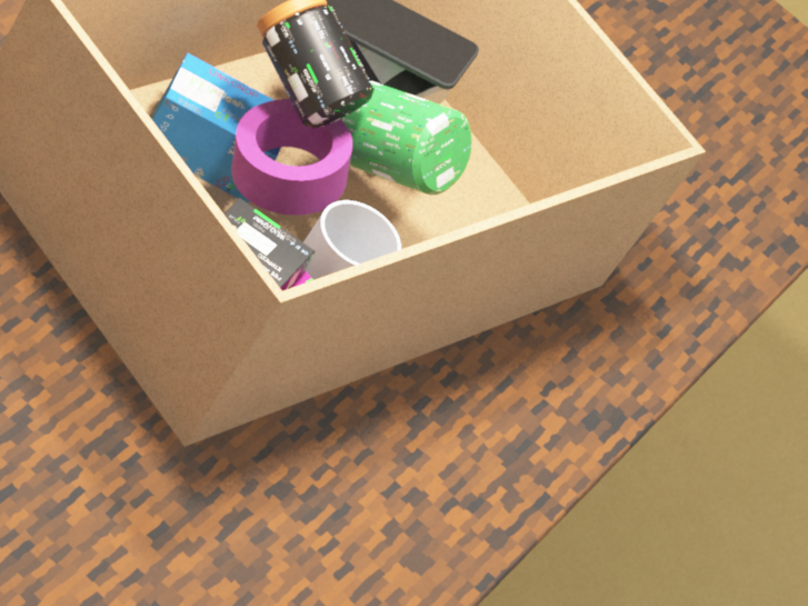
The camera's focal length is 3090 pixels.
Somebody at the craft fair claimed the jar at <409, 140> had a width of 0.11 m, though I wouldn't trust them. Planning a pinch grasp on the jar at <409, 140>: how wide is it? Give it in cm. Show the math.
Depth ≈ 302.5 cm
Edges: (390, 180), (420, 98)
Apparent span = √((420 - 390)² + (180 - 98)²) = 87 px
Actual span = depth · apparent span / focal length = 302.5 · 87 / 3090 = 8.5 cm
